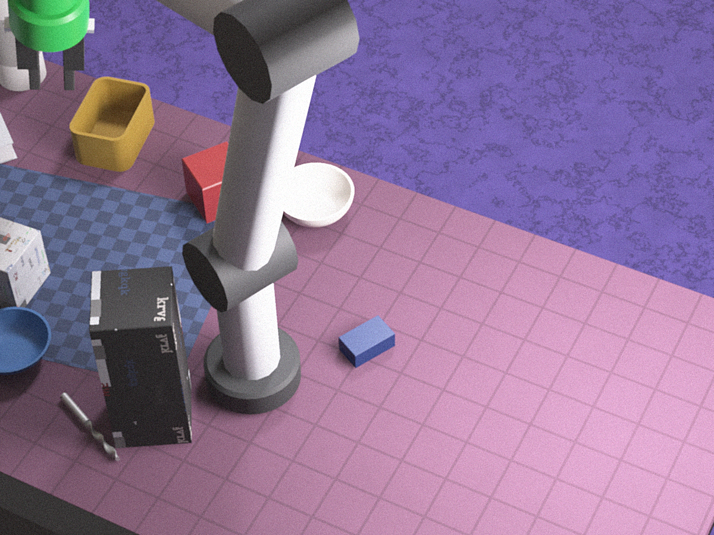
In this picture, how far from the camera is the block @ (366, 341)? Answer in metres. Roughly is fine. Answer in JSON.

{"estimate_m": 1.7}

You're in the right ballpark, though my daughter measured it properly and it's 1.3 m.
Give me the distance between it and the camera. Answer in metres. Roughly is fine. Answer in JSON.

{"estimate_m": 1.3}

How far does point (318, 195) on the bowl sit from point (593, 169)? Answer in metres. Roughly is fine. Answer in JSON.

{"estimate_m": 1}

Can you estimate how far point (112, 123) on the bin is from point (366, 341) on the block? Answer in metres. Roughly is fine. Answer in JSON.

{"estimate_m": 0.4}

